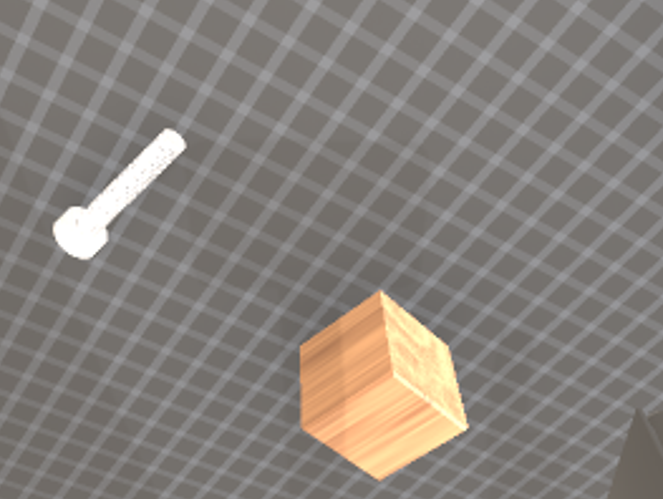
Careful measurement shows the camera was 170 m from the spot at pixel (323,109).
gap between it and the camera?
About 168 mm, going by the photo. Is 170 m a typo?
